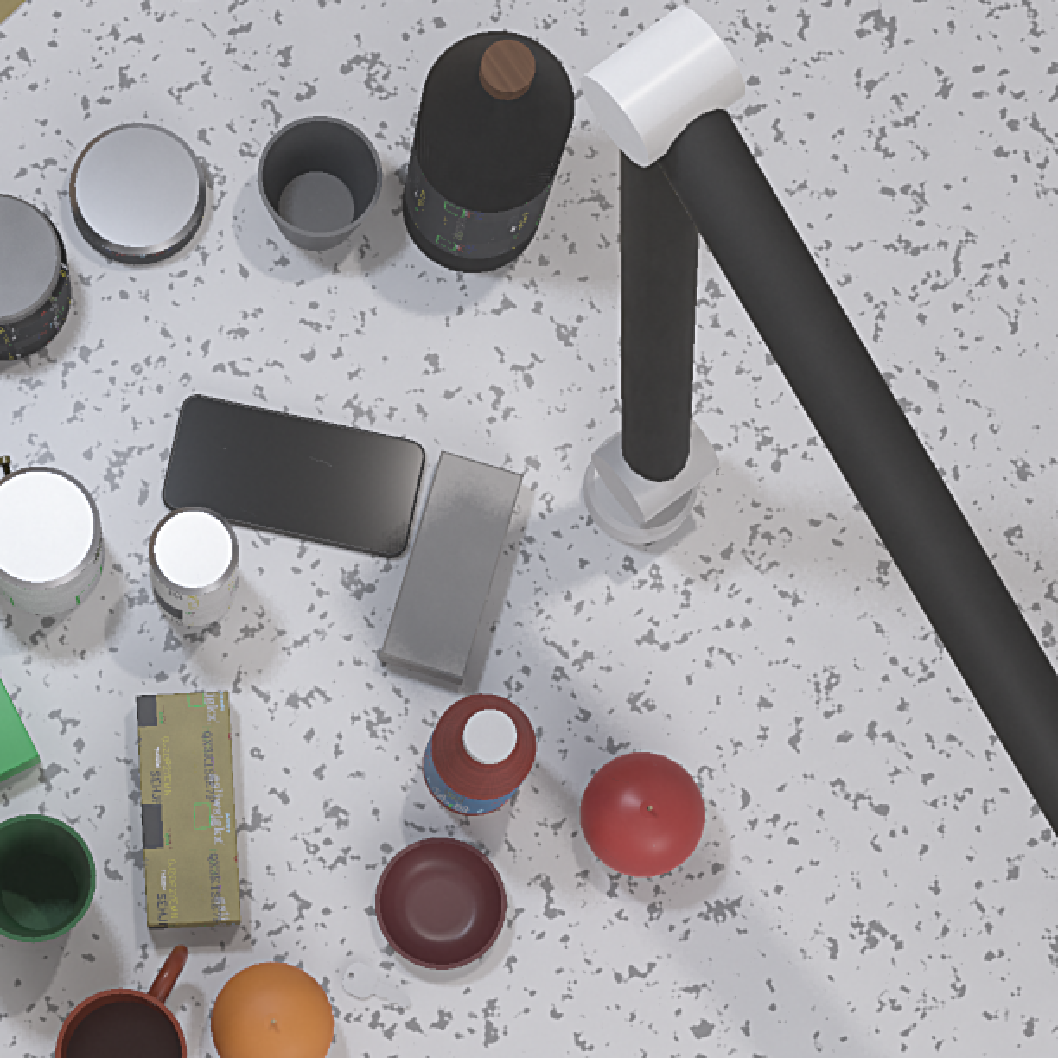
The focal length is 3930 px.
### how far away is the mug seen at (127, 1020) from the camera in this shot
7.8 feet

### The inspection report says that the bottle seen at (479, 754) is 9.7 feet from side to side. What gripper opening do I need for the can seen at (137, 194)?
0.3 feet

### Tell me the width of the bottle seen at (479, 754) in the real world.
About 0.2 feet, going by the photo. Is 9.7 feet a typo?

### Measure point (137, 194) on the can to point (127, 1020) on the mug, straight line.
1.7 feet

